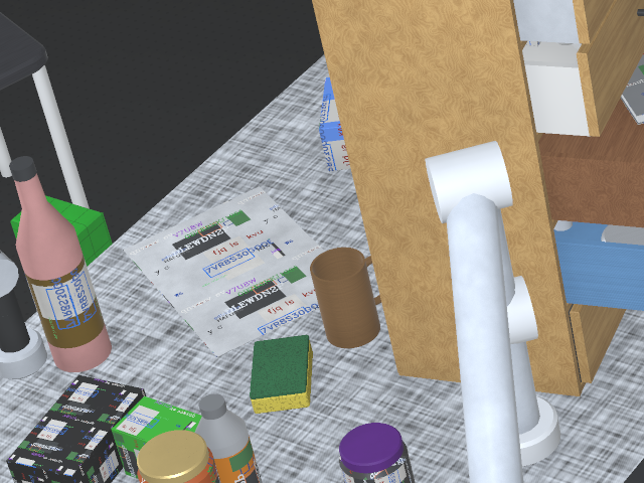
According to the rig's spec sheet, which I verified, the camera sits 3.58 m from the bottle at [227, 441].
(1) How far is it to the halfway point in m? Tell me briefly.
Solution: That would be 1.79 m.
